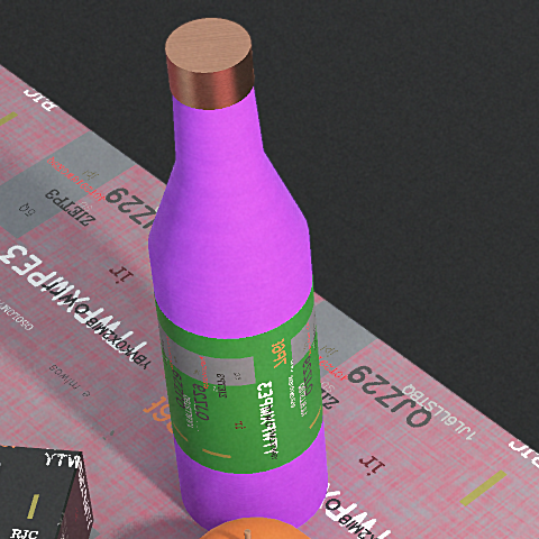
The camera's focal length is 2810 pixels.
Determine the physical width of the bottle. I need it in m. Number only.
0.059
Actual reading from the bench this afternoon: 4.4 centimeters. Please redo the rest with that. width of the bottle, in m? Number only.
0.044
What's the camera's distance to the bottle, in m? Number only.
0.771
